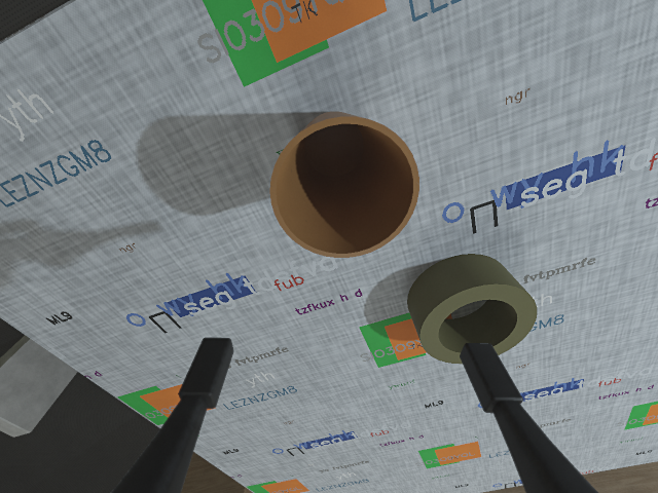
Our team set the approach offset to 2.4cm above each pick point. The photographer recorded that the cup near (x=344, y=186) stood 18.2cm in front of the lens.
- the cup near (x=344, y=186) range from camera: 18.2cm.
